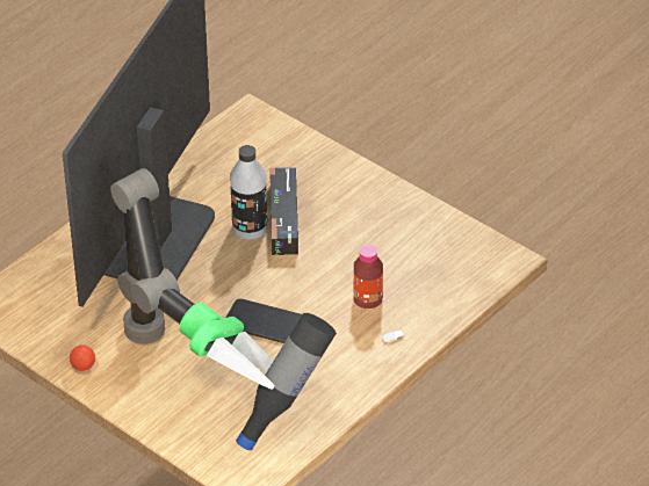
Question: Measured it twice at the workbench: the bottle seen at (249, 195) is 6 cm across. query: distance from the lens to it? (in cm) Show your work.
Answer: True size ≈ 6.0 cm (given)
Endpoints: (231, 192), (266, 191)
Size in pixels = √((266 − 231)² + (192 − 191)²) = 35 px
Focal length ≈ 2420 px
Distance from the camera = focal length × true size / size in pixels = 2420 × 6.0 / 35 = 414.9 cm
